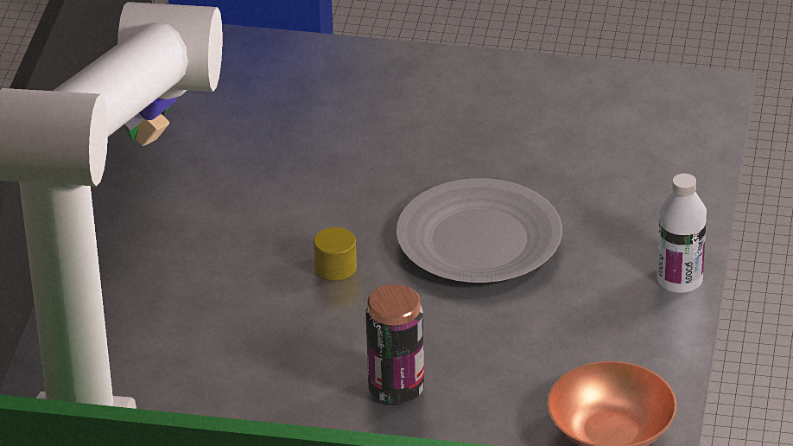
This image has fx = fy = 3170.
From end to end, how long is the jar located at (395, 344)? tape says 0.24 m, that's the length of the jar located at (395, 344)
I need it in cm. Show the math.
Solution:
Actual span ≈ 24.0 cm (your figure)
So the length is 24.0 cm.
